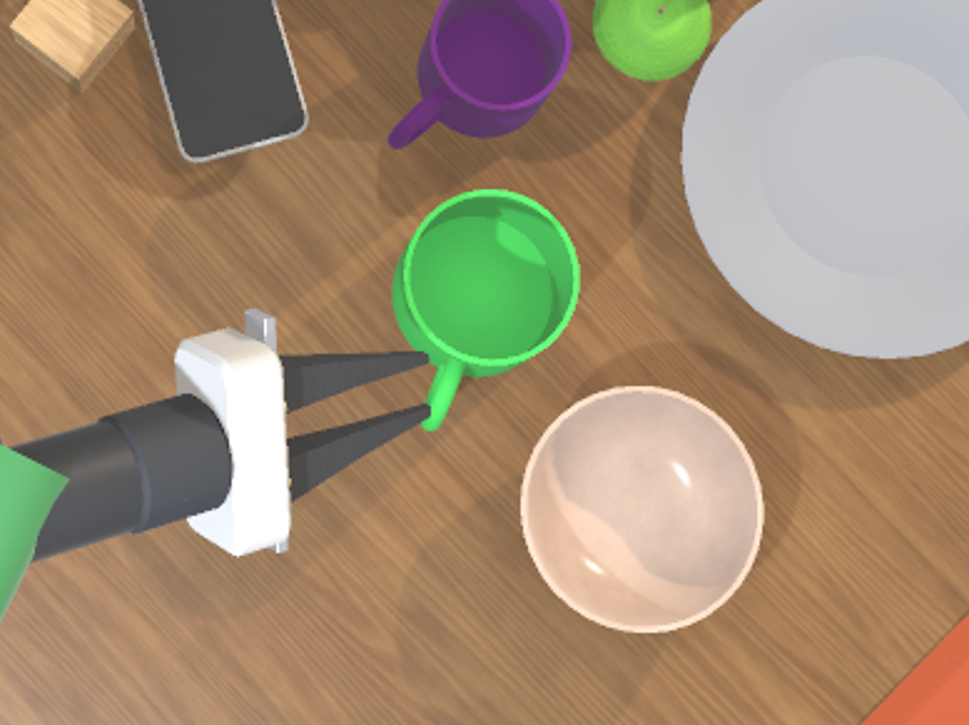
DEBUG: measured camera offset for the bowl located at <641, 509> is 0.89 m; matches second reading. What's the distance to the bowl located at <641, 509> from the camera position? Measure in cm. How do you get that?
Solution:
Depth ≈ 89.0 cm (as stated)
There's nothing to calculate: the depth is 89.0 cm.
